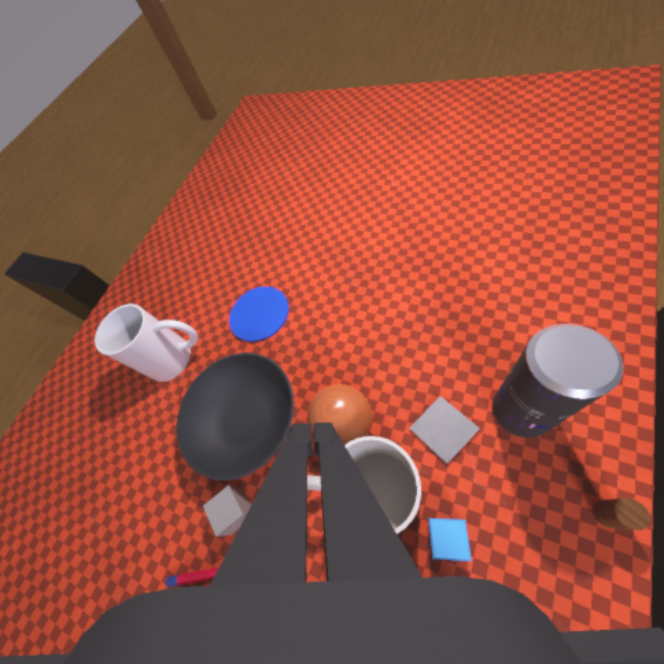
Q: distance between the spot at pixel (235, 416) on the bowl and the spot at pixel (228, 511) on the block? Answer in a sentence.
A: Measured point to point, the spot at pixel (235, 416) on the bowl and the spot at pixel (228, 511) on the block are 4 inches apart.
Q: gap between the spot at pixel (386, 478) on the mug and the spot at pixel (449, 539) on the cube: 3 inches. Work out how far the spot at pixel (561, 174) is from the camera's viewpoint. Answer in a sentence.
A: The spot at pixel (561, 174) is at a depth of 19 inches.
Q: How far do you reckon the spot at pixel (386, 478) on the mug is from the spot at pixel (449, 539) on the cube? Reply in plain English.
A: Straight-line distance, the spot at pixel (386, 478) on the mug to the spot at pixel (449, 539) on the cube: 3 inches.
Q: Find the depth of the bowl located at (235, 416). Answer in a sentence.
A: The z-distance from the camera to the bowl located at (235, 416) is 16 inches.
